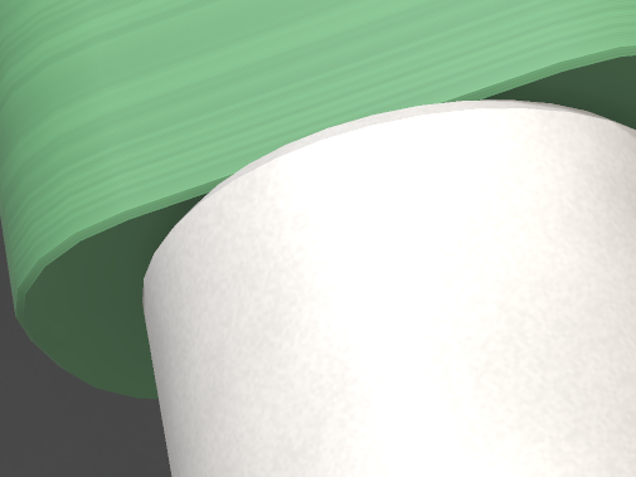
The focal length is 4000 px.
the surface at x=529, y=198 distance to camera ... 44.2 centimeters
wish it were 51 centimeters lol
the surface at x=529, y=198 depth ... 44.2 centimeters
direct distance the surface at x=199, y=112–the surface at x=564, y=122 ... 4.4 centimeters
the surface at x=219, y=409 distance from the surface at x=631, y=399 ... 4.6 centimeters
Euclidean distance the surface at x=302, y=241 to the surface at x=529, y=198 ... 2.6 centimeters
